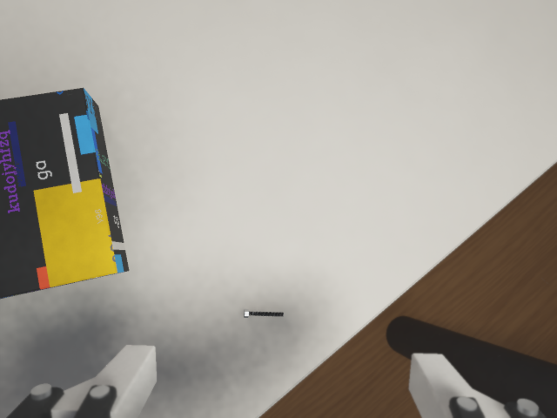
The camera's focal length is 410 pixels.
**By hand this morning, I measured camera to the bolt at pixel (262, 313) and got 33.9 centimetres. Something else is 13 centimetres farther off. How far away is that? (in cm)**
46.9 centimetres

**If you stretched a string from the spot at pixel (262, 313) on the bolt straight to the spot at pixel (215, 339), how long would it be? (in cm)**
About 4.4 centimetres

